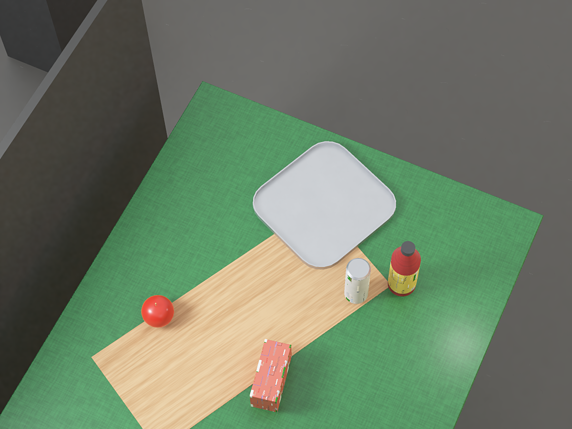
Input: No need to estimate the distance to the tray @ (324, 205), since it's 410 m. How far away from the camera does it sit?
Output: That 410 m doesn't fit this picture. I'd estimate 2.78 m.
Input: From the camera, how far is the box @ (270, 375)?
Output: I'd say 2.52 m.
